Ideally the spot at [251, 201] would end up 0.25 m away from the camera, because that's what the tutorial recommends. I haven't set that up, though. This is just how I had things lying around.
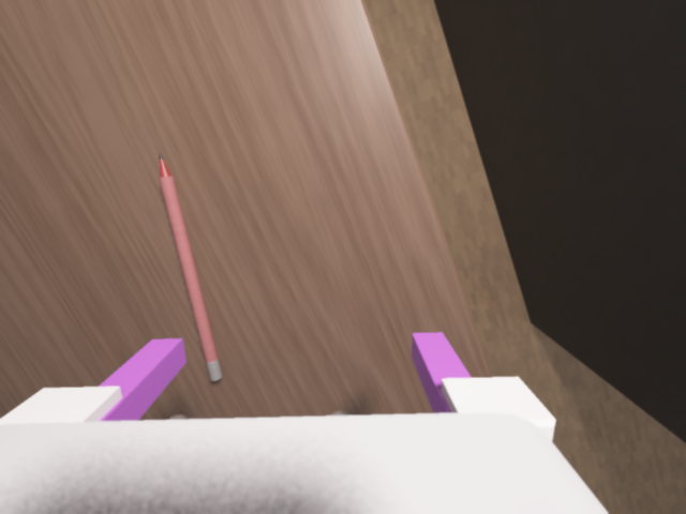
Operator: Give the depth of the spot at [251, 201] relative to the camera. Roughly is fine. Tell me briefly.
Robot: That's 0.19 m.
